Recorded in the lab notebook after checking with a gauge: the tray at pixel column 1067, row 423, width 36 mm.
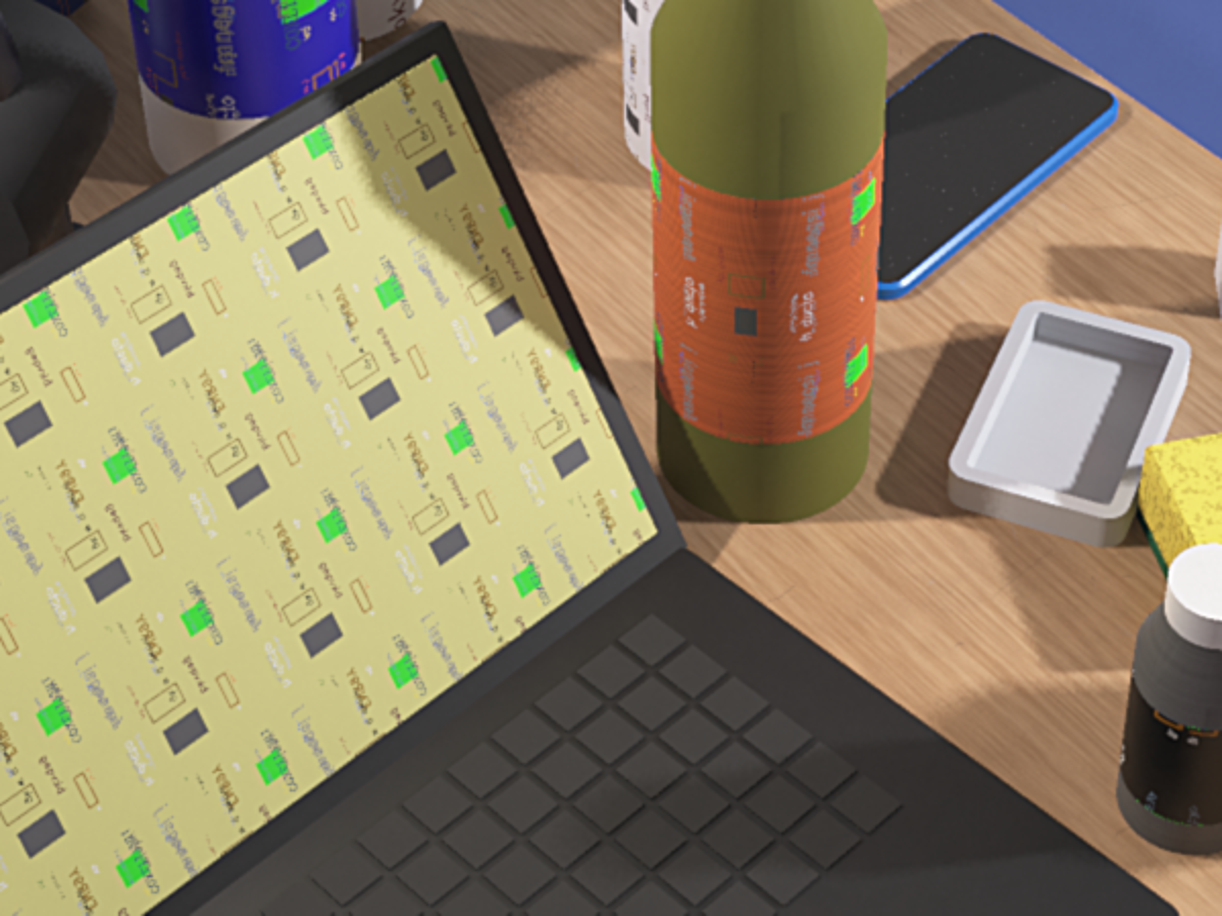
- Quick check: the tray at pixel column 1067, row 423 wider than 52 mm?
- No
